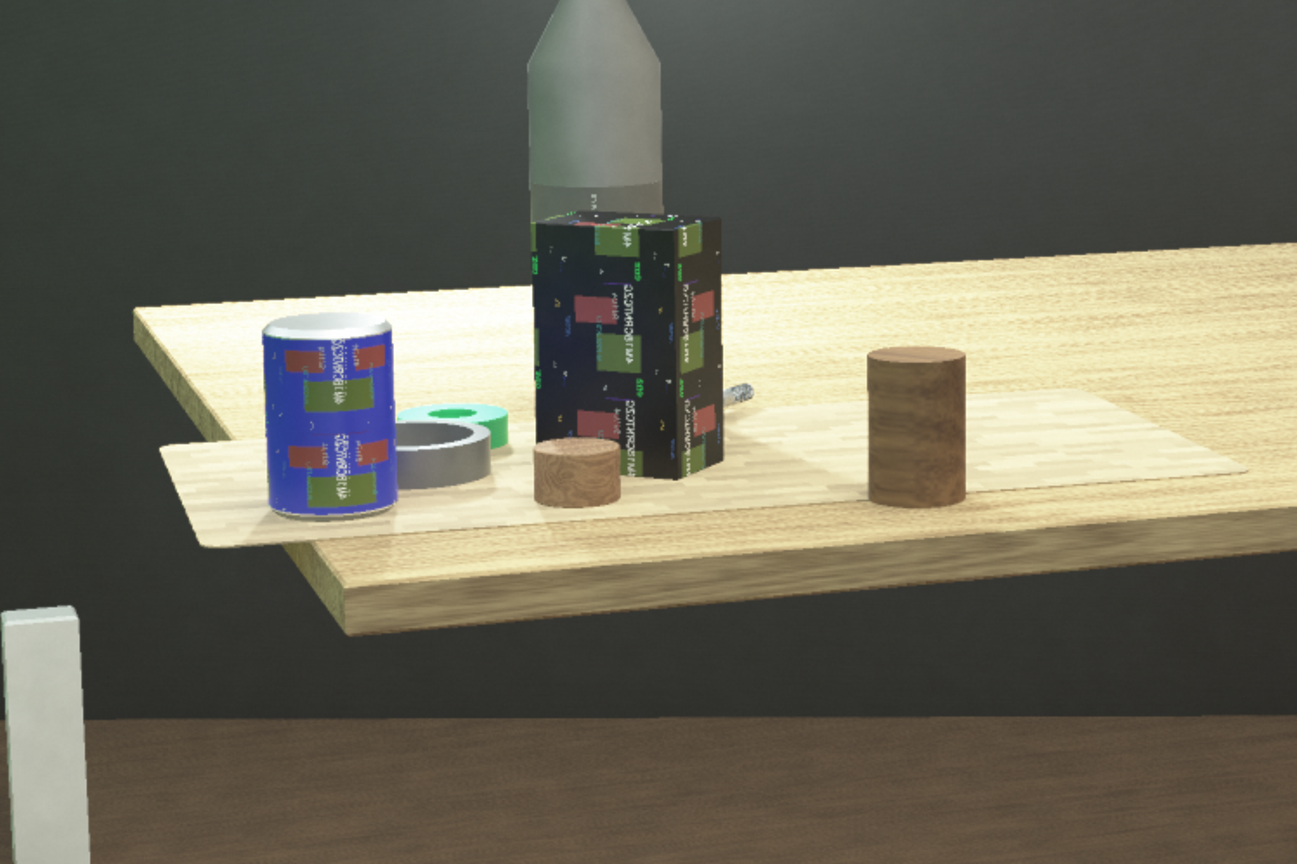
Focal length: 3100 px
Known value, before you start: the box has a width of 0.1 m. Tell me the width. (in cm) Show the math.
Actual span ≈ 10.0 cm (from the question)
There's nothing to calculate: the width is 10.0 cm.
